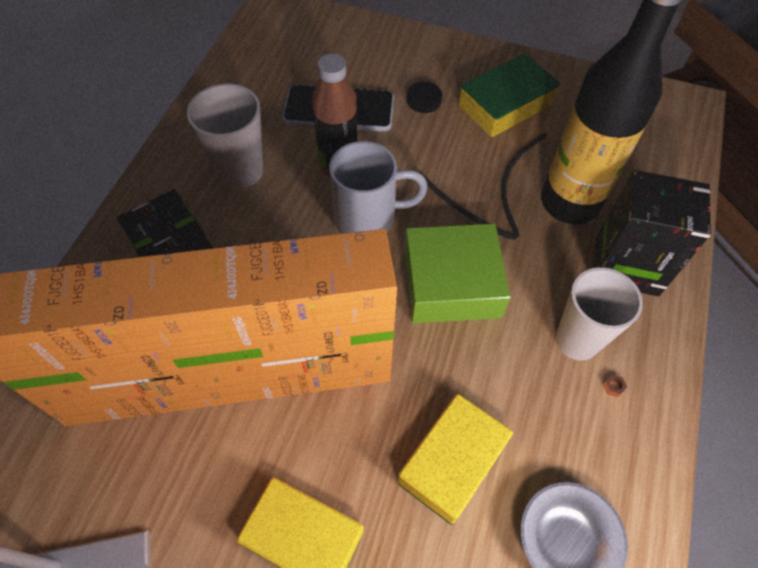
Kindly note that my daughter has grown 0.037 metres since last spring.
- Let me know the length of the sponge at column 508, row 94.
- about 0.119 metres
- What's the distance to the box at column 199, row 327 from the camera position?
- about 0.486 metres
